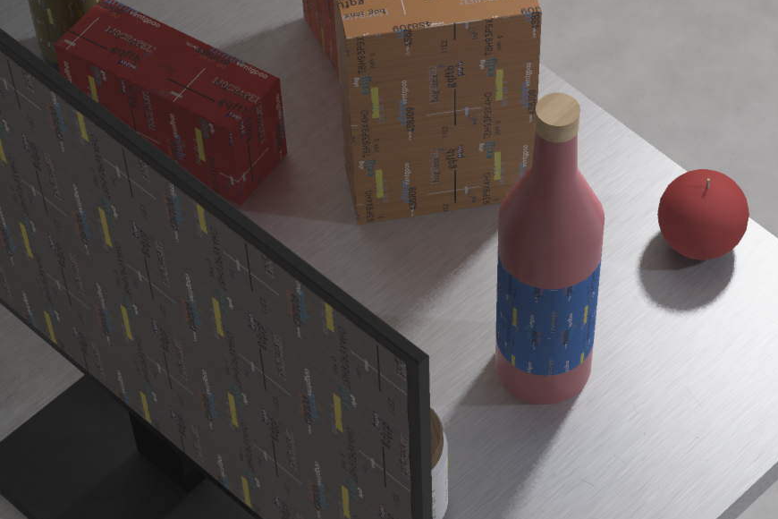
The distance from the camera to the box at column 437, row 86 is 1.55 m.
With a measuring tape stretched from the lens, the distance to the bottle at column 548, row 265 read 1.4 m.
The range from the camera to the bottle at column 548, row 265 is 1.4 m.
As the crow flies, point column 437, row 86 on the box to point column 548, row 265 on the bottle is 0.21 m.
